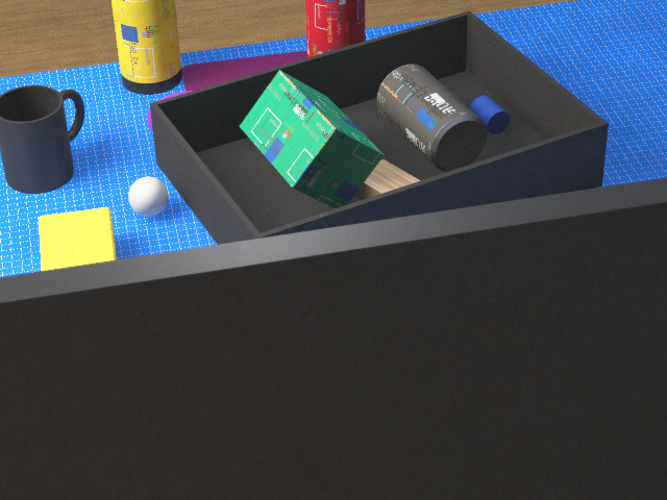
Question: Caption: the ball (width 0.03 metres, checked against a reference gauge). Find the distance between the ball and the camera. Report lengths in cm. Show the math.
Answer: Real span ≈ 3.0 cm (from the question)
Edge pixels: (134, 183), (161, 210)
Span in pixels = √((161 − 134)² + (210 − 183)²) = 38 px
Focal length ≈ 1520 px
Depth = focal length × real span ÷ span in pixels = 1520 × 3.0 ÷ 38 = 120.0 cm
